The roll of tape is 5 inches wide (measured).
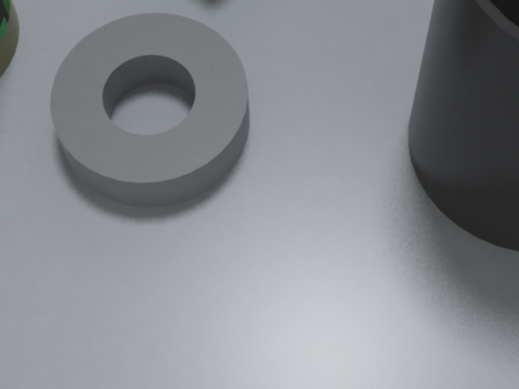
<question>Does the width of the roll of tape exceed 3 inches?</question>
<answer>yes</answer>
